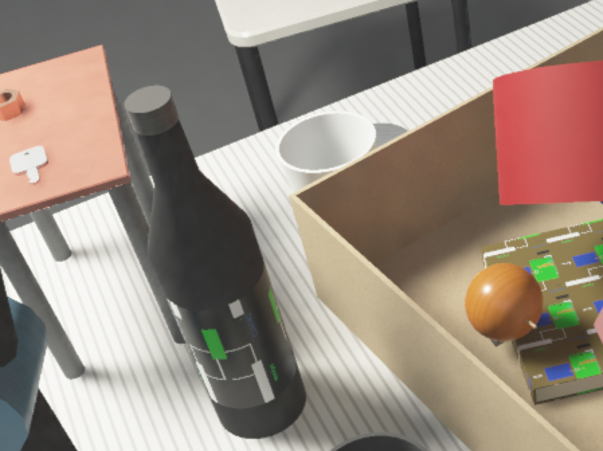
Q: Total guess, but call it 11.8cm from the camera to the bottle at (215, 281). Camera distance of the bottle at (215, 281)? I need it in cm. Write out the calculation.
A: True span ≈ 7.4 cm
Edge pixels: (159, 282), (257, 240)
Span in the image = √((257 − 159)² + (282 − 240)²) = 107 px
Focal length ≈ 1000 px
Distance from the camera = focal length × true span ÷ span in the image = 1000 × 7.4 ÷ 107 = 69.2 cm
